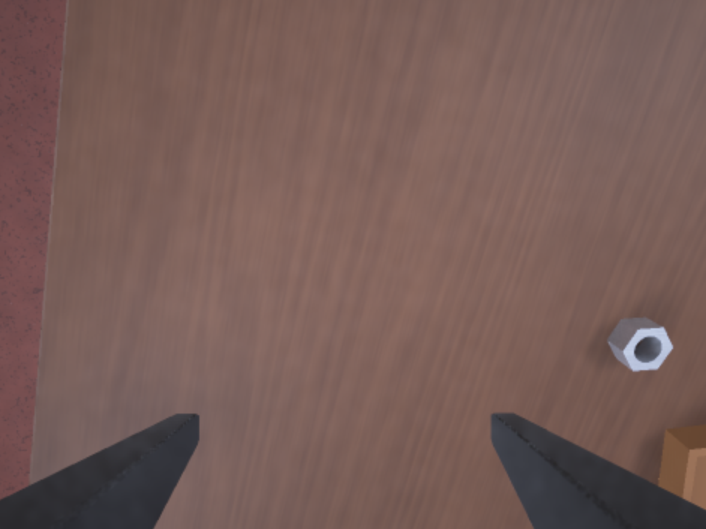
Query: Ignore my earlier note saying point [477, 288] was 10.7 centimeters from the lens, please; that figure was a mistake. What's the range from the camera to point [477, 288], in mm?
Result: Around 169 millimetres
